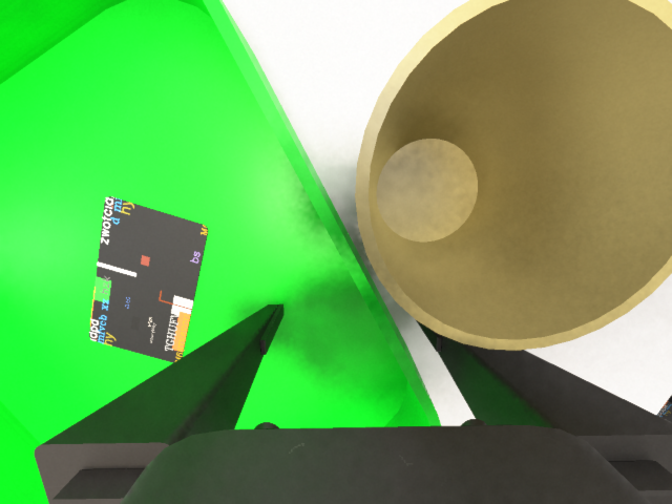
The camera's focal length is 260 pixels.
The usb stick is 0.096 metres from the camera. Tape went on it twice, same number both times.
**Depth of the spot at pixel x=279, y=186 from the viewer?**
0.131 metres

